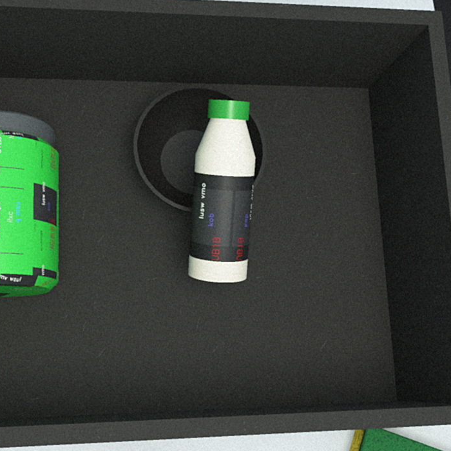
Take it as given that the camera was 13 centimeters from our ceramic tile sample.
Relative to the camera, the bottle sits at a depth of 50 centimeters.
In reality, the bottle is 4 centimeters wide.
